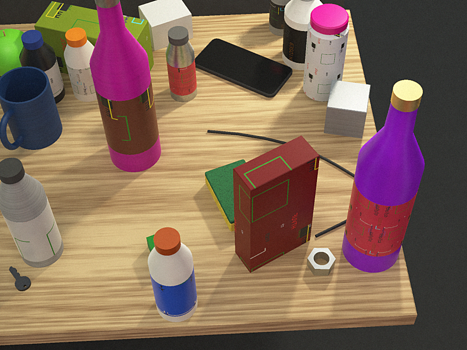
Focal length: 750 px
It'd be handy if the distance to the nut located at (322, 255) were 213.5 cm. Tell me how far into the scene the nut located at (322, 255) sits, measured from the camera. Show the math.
Real size ~ 3.6 cm
Endpoints: (307, 261), (334, 261)
Size in the image = 334 - 307 = 27 px
Depth = focal length * real size / size in the image = 750 * 3.6 / 27 = 100.0 cm
